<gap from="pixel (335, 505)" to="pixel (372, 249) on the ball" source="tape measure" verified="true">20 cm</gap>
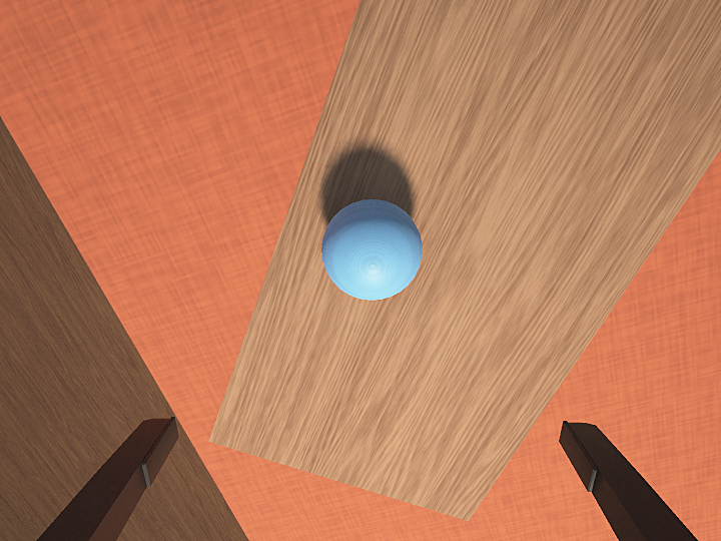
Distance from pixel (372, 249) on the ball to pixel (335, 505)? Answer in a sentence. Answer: Measured in 3D, the distance from pixel (372, 249) on the ball to pixel (335, 505) is 20 cm.
